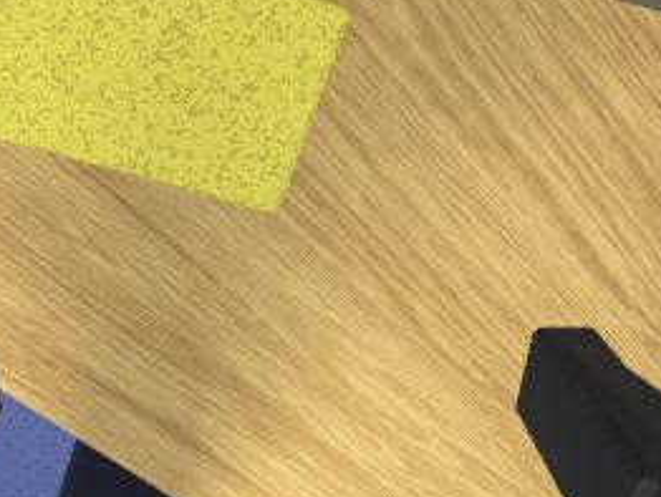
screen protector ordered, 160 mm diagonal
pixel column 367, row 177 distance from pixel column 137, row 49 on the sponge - 110 mm
